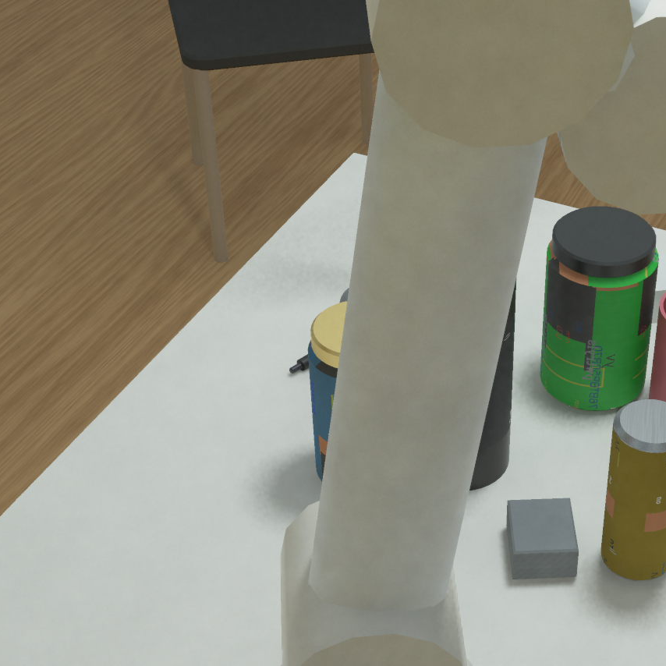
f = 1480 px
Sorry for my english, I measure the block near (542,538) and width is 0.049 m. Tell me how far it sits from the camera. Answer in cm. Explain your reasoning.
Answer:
Real span = 4.9 cm, as given
Edges: (507, 539), (575, 537)
Apparent span = sqrt((575 - 507)**2 + (539 - 537)**2) = 68 px
Distance = focal length * real span / apparent span = 1480 * 4.9 / 68 = 106.6 cm
